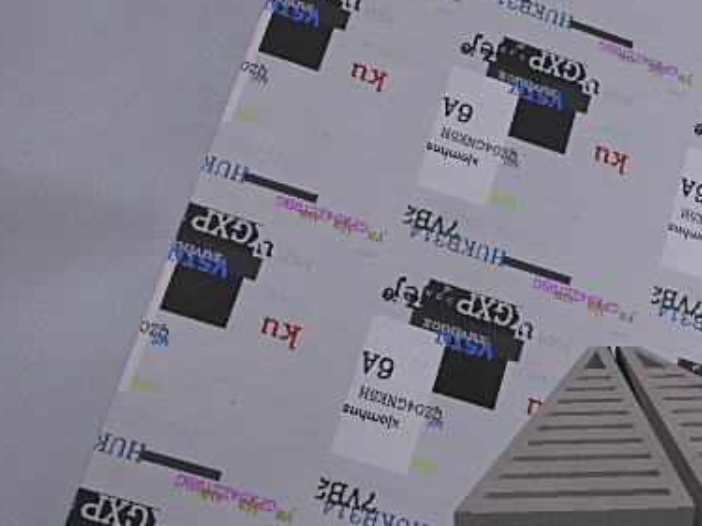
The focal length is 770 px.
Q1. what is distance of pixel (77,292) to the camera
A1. 0.213 meters

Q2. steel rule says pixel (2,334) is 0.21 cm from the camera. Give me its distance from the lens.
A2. Roughly 0.212 meters. The 0.21 cm figure must have the wrong number or unit.

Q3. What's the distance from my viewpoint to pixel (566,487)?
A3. 0.102 meters

